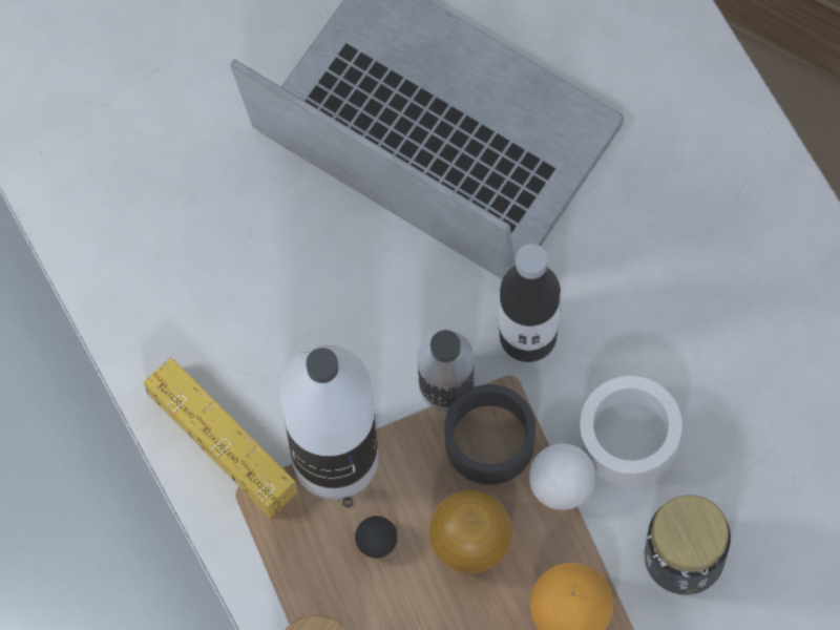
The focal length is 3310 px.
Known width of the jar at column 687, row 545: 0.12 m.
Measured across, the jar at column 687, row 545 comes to 0.12 m.
